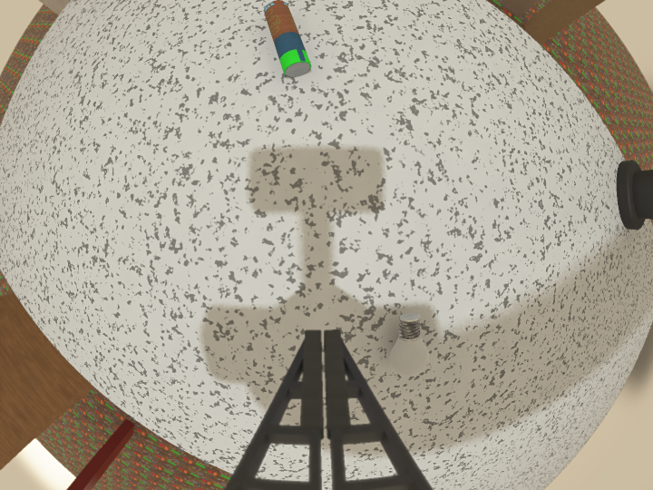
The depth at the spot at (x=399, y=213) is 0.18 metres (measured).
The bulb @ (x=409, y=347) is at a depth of 0.16 metres.
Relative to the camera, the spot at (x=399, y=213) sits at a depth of 0.18 metres.
